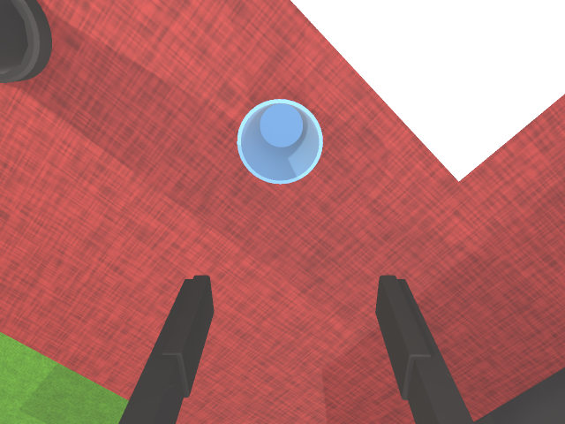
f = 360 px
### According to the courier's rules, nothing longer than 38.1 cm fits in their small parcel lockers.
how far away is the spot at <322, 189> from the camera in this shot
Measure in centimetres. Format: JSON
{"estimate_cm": 39.2}

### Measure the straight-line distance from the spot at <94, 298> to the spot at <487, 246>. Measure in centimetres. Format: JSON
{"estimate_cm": 48.3}

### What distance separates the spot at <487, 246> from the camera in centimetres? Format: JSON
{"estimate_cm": 41.9}

